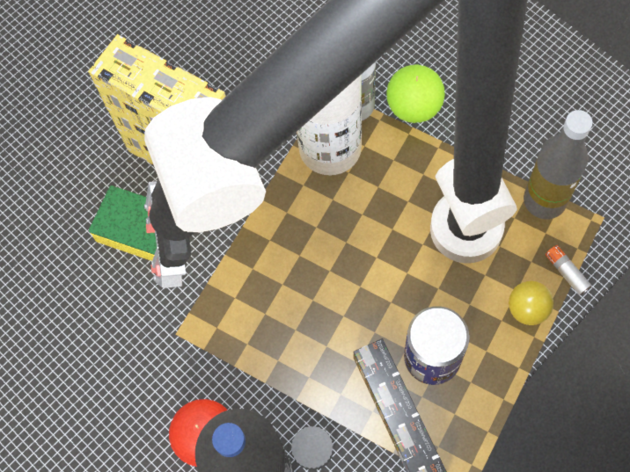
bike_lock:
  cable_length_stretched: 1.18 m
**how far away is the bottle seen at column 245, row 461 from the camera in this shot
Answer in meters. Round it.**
0.99

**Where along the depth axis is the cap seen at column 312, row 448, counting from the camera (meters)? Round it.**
1.24

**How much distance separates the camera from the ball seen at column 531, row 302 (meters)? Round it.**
1.26

